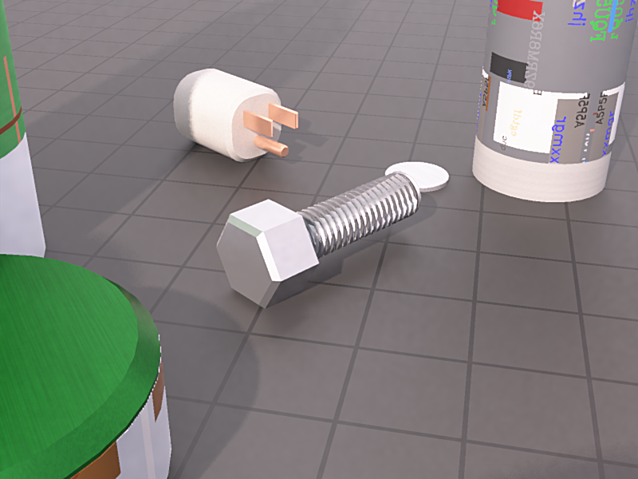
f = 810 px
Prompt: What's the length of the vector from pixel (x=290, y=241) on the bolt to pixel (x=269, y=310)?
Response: 2.1 cm

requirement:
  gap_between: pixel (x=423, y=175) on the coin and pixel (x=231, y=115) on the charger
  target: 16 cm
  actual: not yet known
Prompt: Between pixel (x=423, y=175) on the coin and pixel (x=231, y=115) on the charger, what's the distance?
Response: 7.7 cm

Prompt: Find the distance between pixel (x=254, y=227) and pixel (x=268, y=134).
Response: 9 cm

